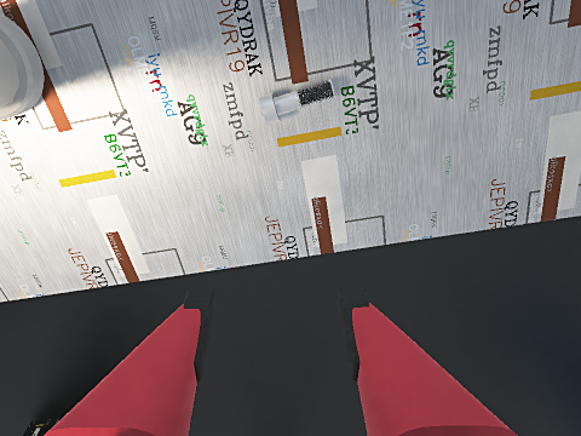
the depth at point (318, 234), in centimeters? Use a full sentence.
The distance between the lens and point (318, 234) is 41.2 cm.
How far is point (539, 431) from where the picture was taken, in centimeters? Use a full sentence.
The camera sees point (539, 431) at a depth of 208.5 cm.
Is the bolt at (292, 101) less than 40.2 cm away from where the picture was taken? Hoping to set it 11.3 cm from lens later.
Yes.
